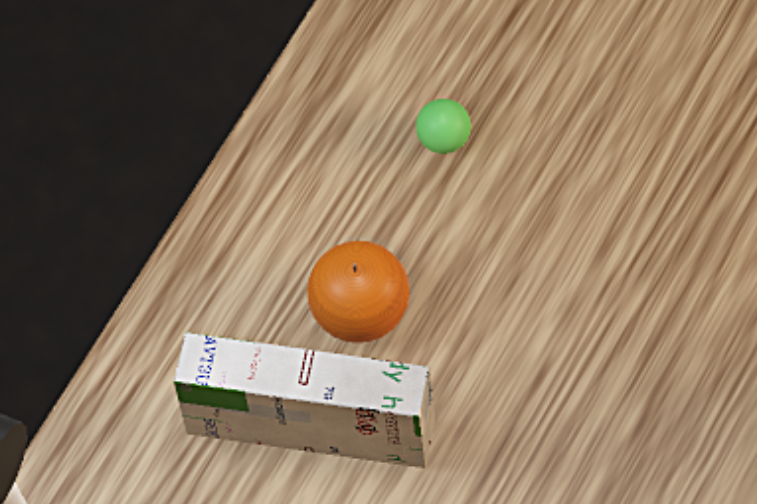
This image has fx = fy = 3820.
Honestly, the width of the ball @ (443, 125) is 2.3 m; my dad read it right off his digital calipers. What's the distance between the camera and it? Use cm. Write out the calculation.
2.3 m can't be right, so I'll go by the picture.
True size ≈ 3.8 cm
Opposite edges: (416, 126), (469, 126)
Size in the image = 469 − 416 = 53 px
Distance = focal length × true size ÷ size in the image = 3820 × 3.8 ÷ 53 = 273.9 cm
